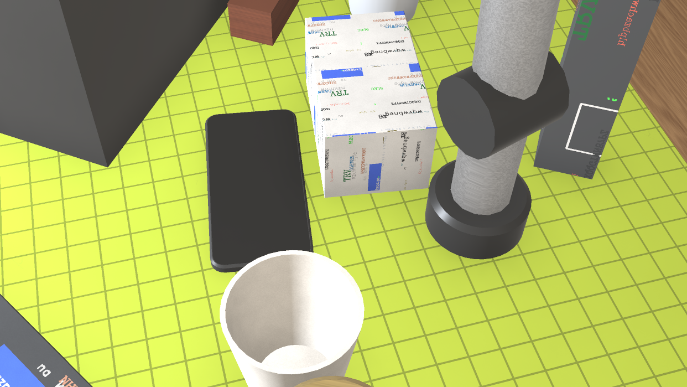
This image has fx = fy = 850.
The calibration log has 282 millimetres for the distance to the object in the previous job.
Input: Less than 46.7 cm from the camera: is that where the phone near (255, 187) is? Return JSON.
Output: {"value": false}
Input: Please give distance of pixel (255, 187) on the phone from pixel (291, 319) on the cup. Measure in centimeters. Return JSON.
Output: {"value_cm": 13}
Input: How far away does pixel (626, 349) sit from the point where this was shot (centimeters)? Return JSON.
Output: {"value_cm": 55.6}
